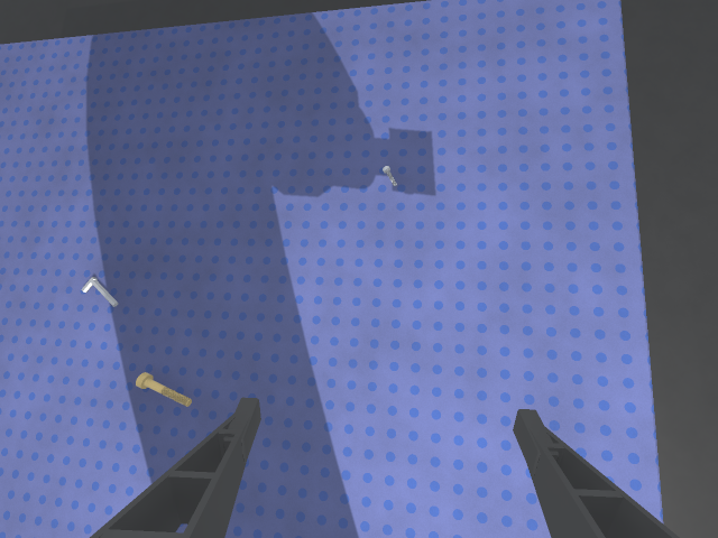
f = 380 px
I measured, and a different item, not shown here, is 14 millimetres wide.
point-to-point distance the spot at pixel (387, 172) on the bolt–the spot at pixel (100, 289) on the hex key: 256 millimetres
